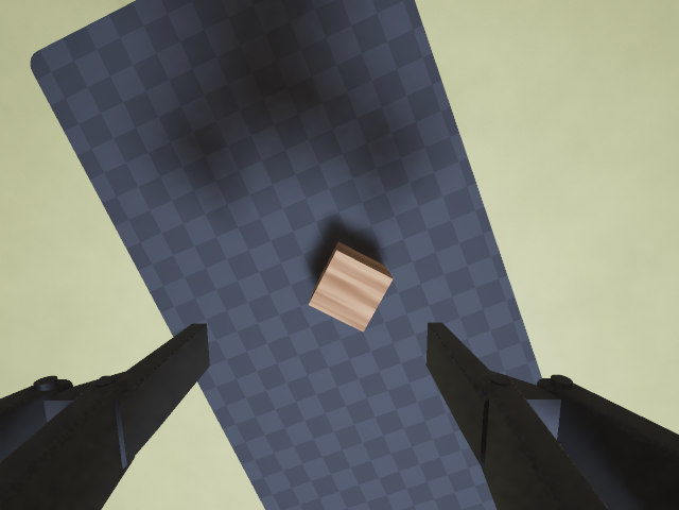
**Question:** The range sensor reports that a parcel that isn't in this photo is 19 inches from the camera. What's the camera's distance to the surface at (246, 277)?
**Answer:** Approx. 9.1 inches

